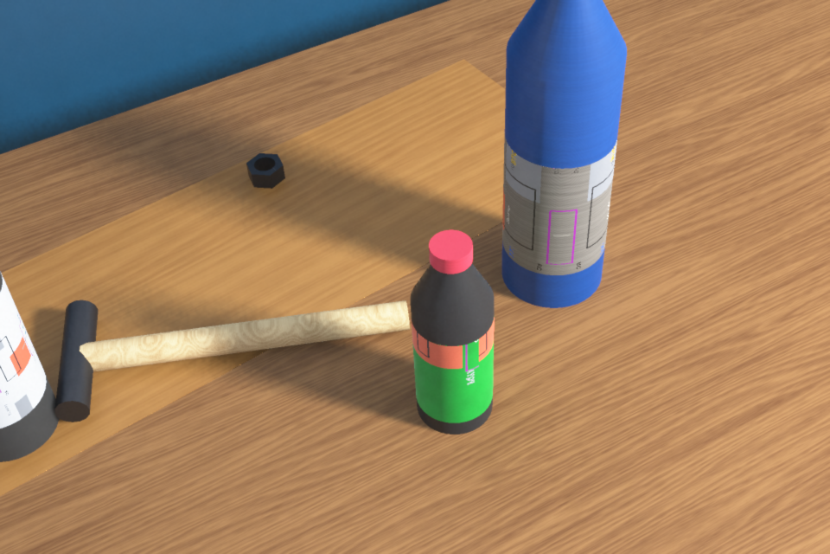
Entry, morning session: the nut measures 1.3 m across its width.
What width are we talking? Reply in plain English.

About 1.3in, going by the photo. Is 1.3 m a typo?

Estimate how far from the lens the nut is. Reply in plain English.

The depth is 41.9in.

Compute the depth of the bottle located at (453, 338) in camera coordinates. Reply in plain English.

Roughly 30.6in from the viewpoint.

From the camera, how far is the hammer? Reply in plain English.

Approximately 35.6in.

